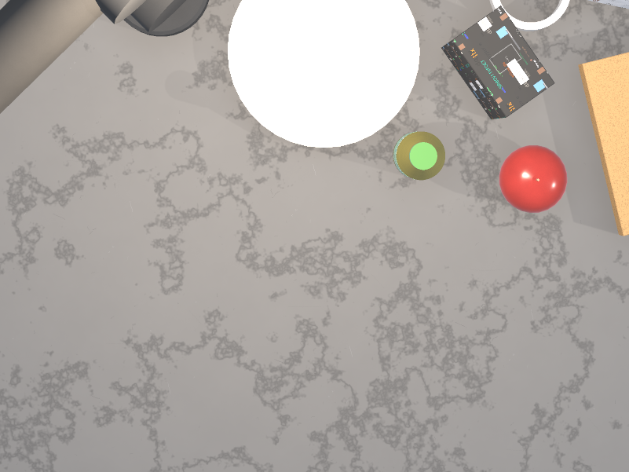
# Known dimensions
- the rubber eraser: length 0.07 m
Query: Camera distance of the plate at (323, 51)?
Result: 2.01 m
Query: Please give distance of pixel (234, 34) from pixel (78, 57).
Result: 0.18 m
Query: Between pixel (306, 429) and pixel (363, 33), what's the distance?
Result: 0.47 m
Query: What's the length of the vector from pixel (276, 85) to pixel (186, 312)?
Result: 0.28 m
